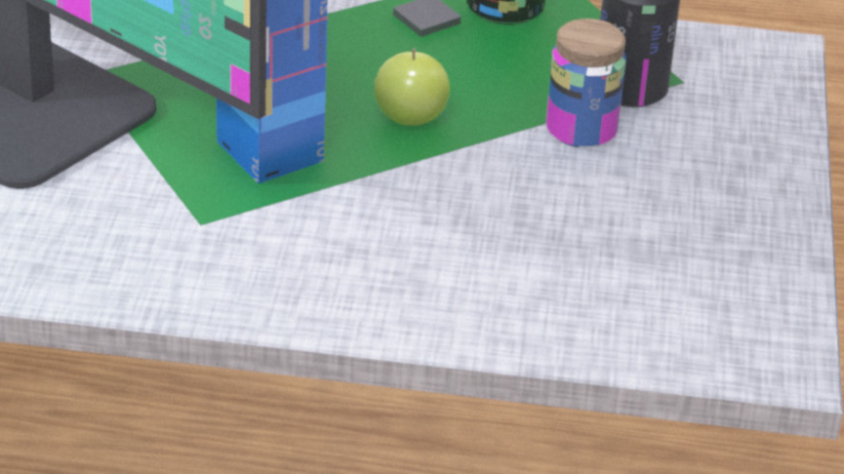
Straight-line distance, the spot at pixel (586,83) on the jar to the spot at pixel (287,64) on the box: 0.25 meters.
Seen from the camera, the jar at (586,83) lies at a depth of 1.8 meters.
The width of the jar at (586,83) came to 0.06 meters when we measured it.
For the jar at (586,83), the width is 0.06 meters.
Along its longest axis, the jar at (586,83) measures 0.11 meters.
